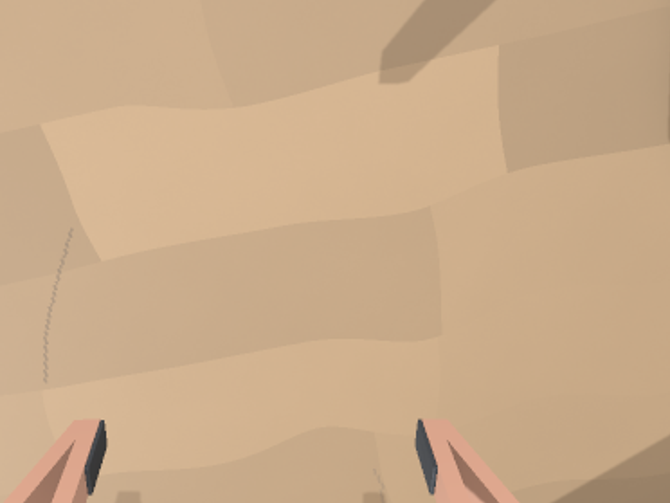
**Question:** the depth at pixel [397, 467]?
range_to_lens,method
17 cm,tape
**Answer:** 17 cm

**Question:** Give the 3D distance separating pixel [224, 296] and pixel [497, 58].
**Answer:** 7.1 cm

